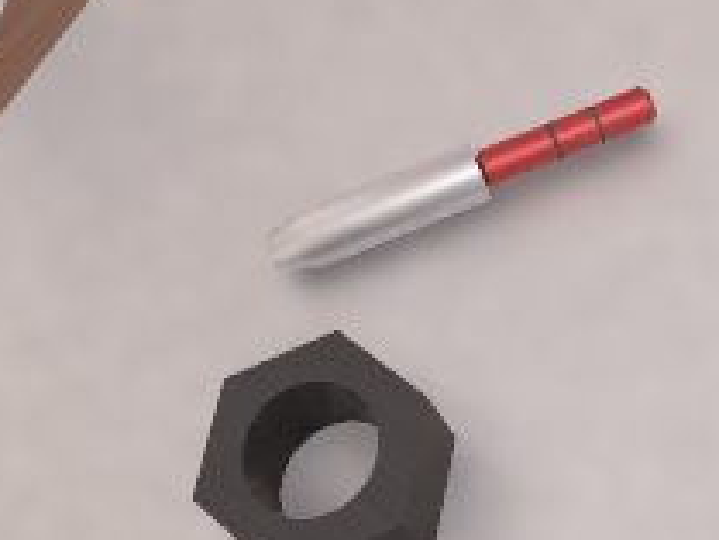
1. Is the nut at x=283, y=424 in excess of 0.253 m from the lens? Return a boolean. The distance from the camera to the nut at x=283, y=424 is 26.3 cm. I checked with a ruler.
true
